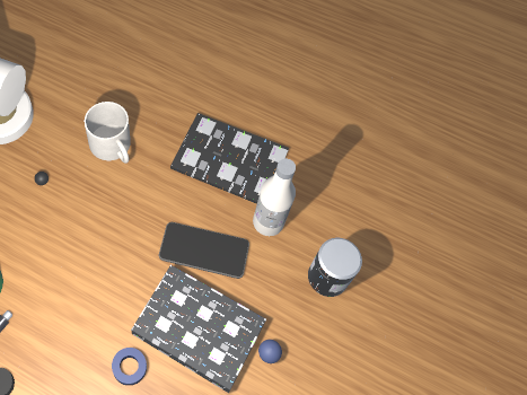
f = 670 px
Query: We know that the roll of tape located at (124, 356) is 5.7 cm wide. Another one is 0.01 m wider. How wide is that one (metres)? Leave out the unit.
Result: 0.067
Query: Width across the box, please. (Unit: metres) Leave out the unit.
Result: 0.19
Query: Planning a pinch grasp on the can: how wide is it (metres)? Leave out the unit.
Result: 0.07
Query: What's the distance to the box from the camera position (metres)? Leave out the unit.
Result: 1.153
